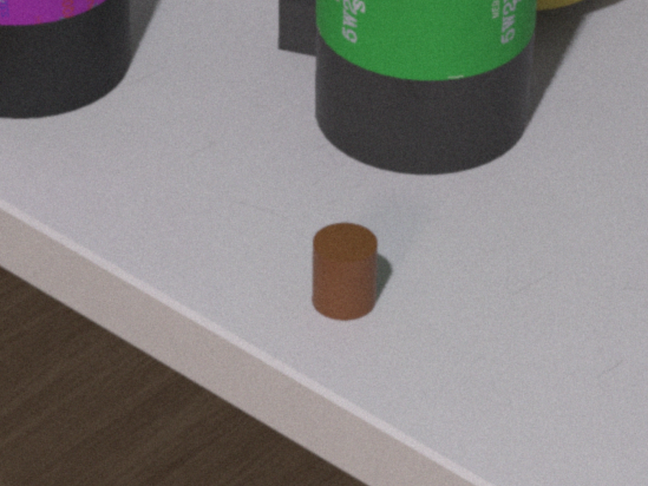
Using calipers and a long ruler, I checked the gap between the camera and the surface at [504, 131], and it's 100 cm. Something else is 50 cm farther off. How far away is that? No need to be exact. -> 150 cm
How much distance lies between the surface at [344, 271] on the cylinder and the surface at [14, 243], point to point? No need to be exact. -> around 13 cm
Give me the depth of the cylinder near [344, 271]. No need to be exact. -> around 92 cm
